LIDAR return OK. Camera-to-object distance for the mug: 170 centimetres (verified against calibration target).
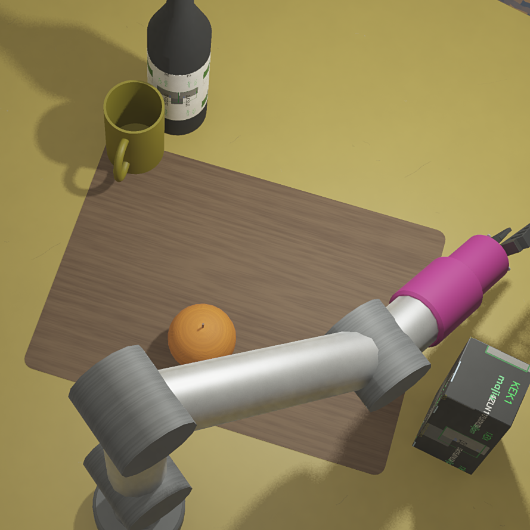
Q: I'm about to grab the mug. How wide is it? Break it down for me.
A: Depth = 170.0 cm (from the question)
Endpoints: (105, 132), (164, 128)
Size in the image = √((164 - 105)² + (132 - 128)²) = 59 px
Focal length ≈ 1400 px
True size = depth × size in the image / focal length = 170.0 × 59 / 1400 = 7.2 cm
